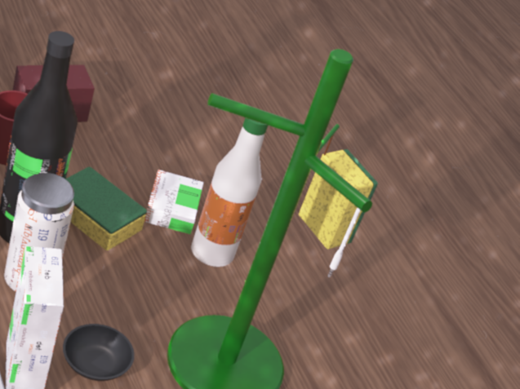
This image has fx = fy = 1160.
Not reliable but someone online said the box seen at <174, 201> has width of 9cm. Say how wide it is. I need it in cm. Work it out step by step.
Depth: about 158.6 cm
Endpoints: (151, 195), (197, 208)
Apparent size = sqrt((197 - 151)^2 + (208 - 195)^2) = 48 px
True size = depth * apparent size / focal length = 158.6 * 48 / 1160 = 6.6 cm
